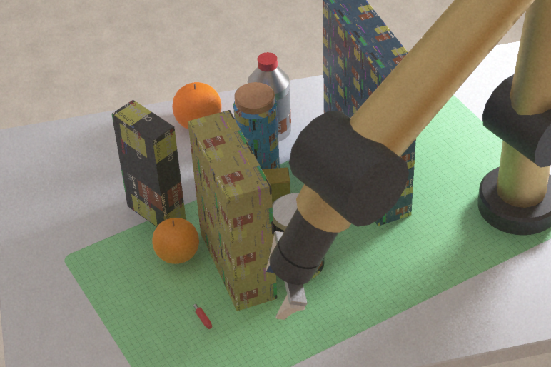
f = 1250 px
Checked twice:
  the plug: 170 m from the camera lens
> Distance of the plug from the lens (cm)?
I think there's been a mix-up: it looks like 170 cm, not 170 m.
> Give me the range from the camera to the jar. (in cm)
roughly 180 cm
